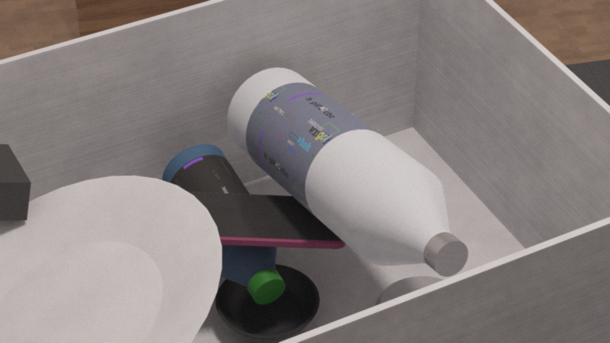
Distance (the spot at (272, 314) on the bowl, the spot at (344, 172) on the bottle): 187 millimeters
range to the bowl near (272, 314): 1312 millimeters
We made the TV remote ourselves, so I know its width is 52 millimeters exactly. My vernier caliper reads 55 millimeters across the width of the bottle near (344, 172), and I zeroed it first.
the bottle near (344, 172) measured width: 55 millimeters
